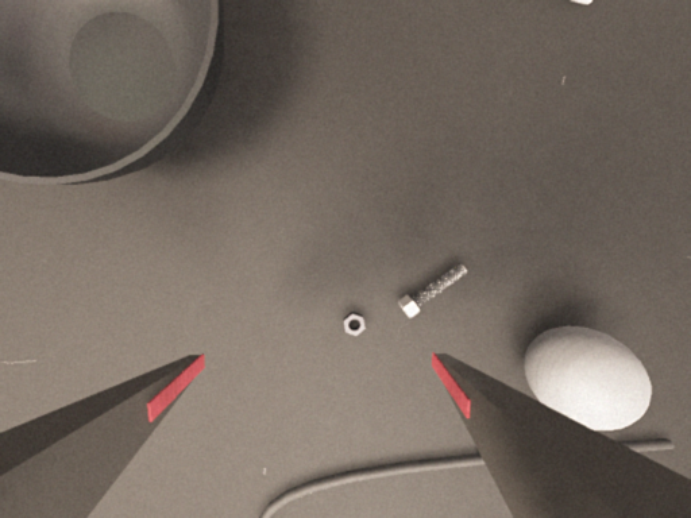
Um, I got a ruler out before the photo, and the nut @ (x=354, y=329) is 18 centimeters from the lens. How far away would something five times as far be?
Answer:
90 centimeters
